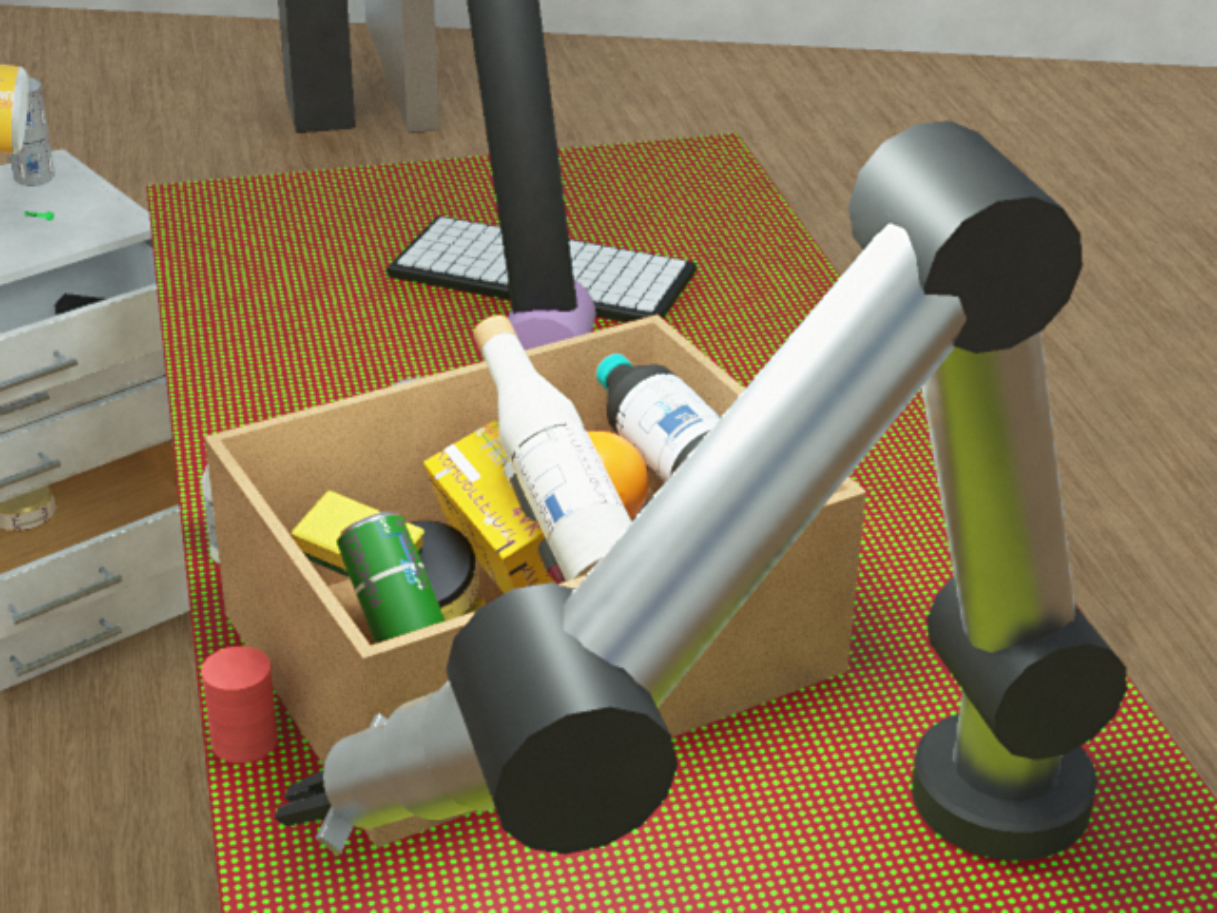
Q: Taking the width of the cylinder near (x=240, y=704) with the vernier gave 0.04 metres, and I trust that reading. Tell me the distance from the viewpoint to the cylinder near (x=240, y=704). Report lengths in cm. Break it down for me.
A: Physical size ~ 4.0 cm (as stated)
Edge pixels: (207, 708), (273, 701)
Apparent size = sqrt((273 - 207)**2 + (708 - 701)**2) = 66 px
Focal length ~ 1950 px
Depth = focal length * physical size / apparent size = 1950 * 4.0 / 66 = 118.2 cm
